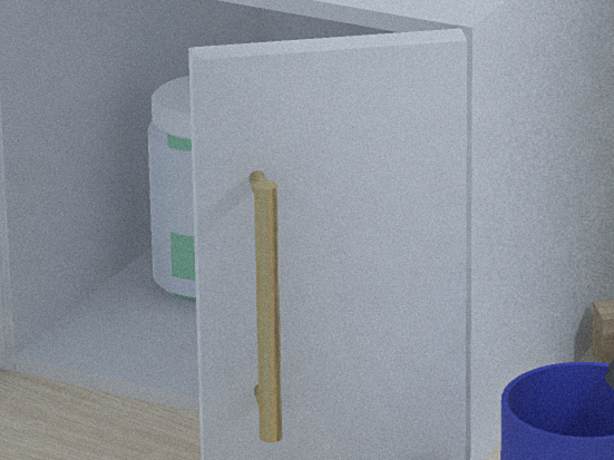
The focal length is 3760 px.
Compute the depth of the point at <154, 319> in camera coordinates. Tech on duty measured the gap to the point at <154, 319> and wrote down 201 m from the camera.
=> It looks closer to 201 centimeters, so I'd double-check that 201 m.
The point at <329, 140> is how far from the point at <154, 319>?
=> approx 28 centimeters
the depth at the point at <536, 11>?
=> 183 centimeters.
